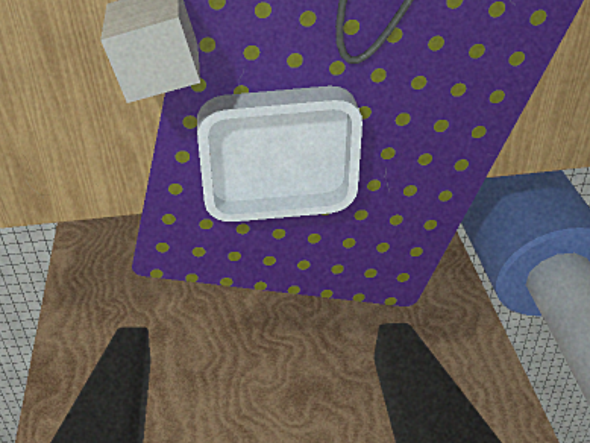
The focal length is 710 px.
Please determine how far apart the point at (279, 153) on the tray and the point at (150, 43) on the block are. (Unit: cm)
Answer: About 13.2 cm.
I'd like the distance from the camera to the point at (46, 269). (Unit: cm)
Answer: About 129.4 cm.
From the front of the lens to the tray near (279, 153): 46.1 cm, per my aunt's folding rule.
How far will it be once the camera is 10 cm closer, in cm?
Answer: 36.1 cm.
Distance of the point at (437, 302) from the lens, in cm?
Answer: About 86.3 cm.
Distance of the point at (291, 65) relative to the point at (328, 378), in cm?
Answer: About 44.2 cm.
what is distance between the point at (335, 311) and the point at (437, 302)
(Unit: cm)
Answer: About 12.1 cm.
